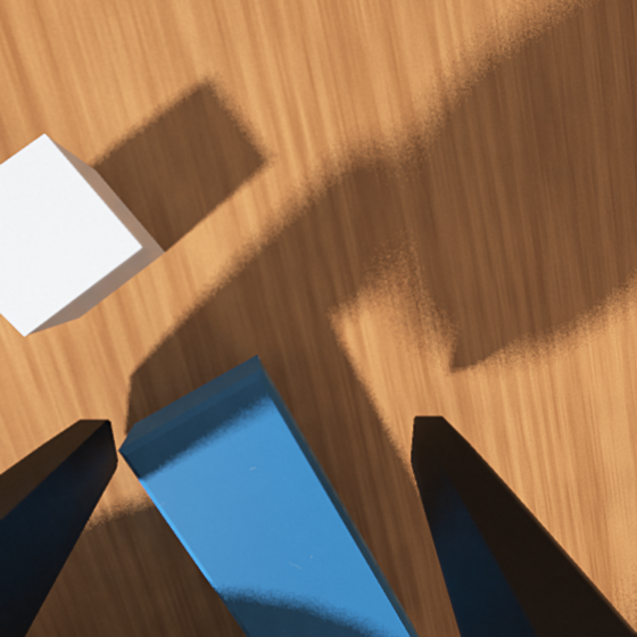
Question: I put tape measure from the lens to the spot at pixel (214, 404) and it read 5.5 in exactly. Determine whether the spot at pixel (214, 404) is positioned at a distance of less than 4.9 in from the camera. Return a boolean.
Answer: False

